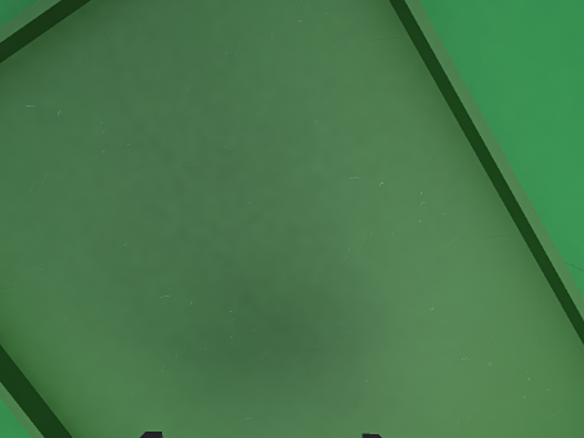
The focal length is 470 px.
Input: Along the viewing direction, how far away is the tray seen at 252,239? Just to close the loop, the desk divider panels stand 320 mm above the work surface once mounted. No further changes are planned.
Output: 181 mm
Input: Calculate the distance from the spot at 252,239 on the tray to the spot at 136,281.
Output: 49 mm
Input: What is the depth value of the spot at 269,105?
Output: 174 mm
